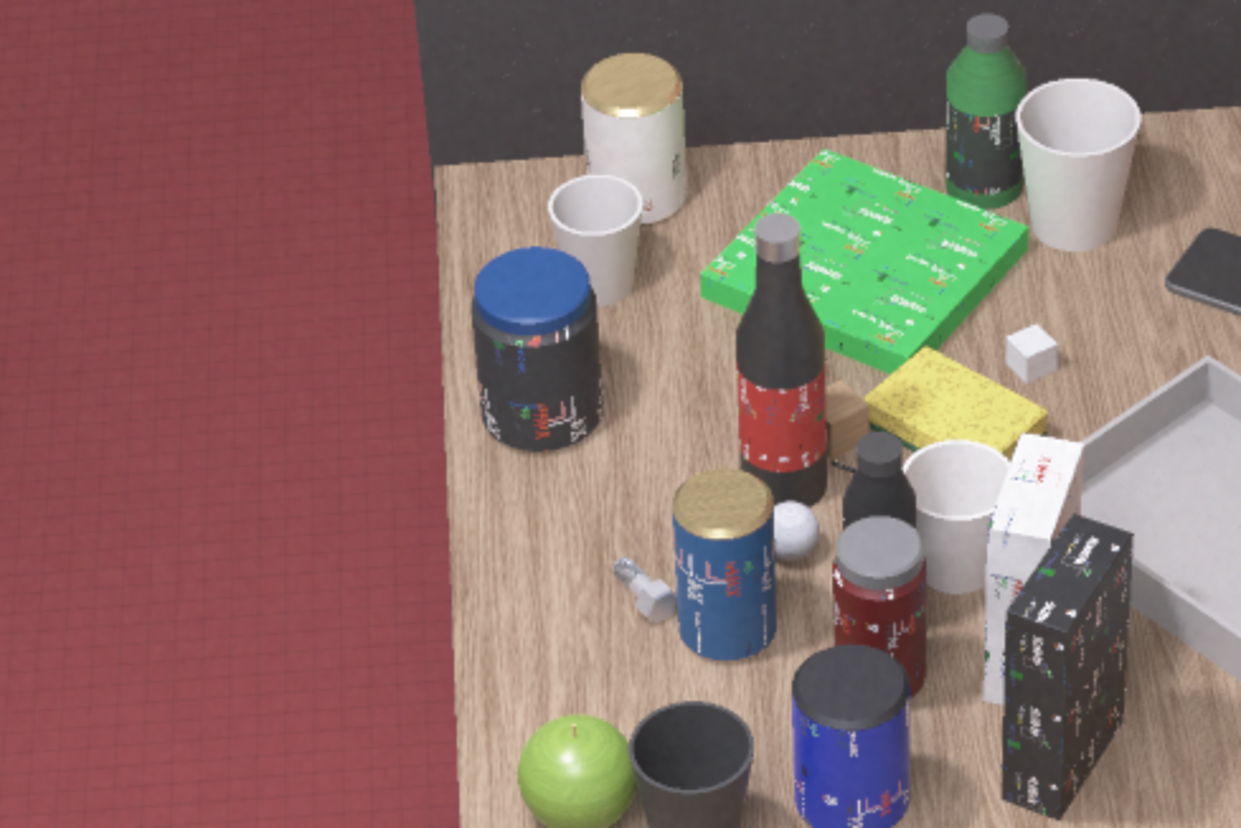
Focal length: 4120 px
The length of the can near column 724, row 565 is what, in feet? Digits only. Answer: 0.4
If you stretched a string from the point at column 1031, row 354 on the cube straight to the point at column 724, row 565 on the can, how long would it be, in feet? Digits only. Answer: 1.2
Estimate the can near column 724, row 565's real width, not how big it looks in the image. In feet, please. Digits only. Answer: 0.2
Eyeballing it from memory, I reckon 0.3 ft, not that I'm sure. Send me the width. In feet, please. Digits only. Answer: 0.2
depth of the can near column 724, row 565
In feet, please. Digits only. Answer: 8.8
